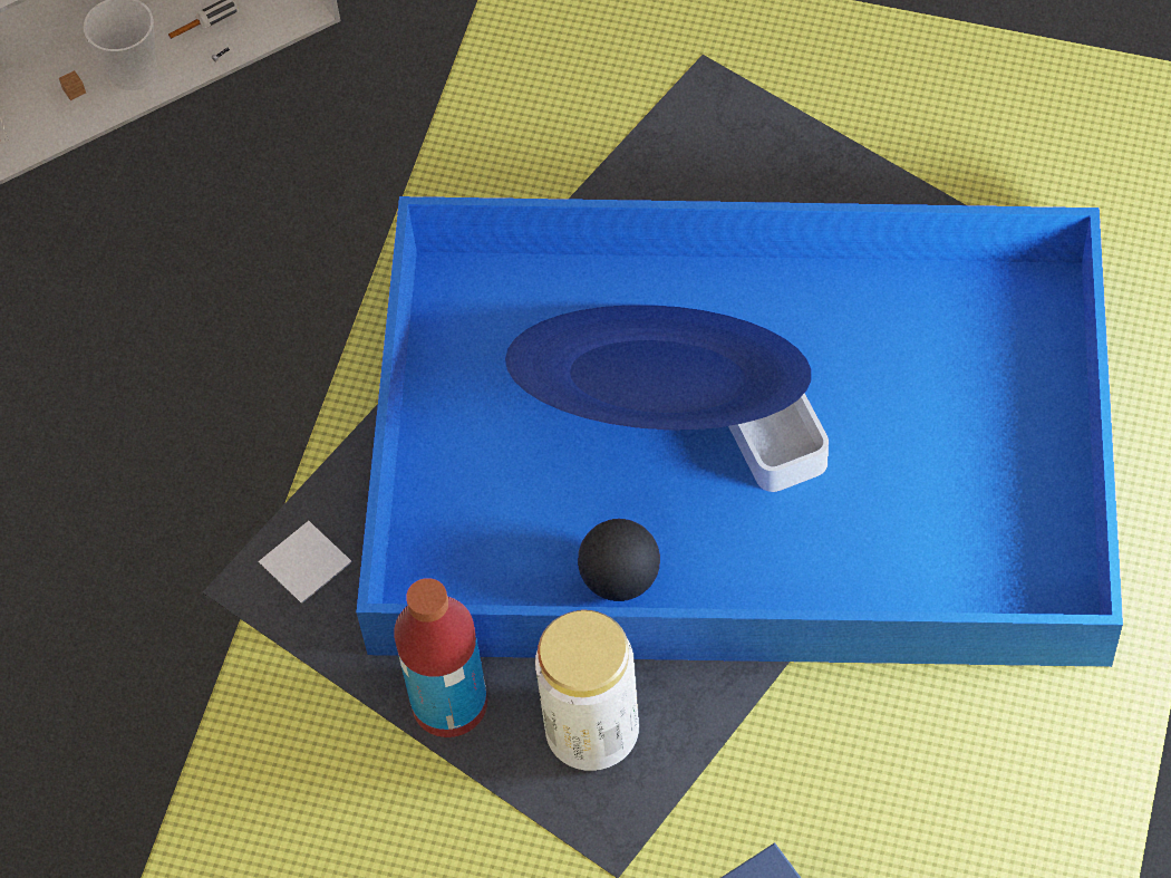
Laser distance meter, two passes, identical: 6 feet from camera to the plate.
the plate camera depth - 6 feet
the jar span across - 0.2 feet
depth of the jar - 5.3 feet
